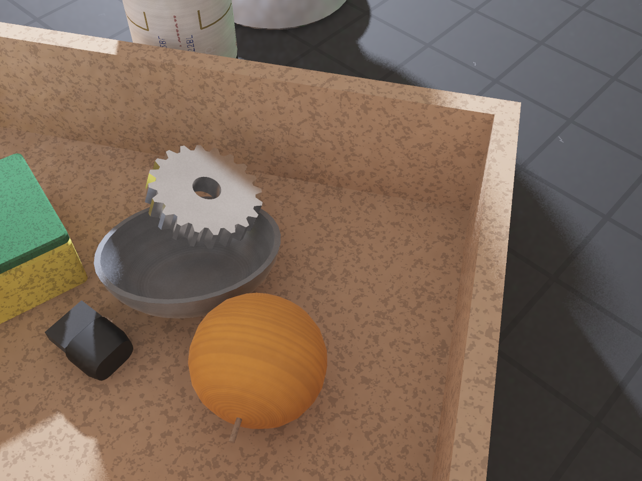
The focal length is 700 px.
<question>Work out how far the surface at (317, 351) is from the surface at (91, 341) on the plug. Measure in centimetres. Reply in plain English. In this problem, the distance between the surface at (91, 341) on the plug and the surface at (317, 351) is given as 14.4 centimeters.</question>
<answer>A string stretched from the surface at (91, 341) on the plug to the surface at (317, 351) would measure 14.4 centimeters.</answer>
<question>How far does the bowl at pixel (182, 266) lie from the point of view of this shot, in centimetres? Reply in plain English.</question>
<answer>Measured from the camera, the bowl at pixel (182, 266) is 47.5 centimeters away.</answer>
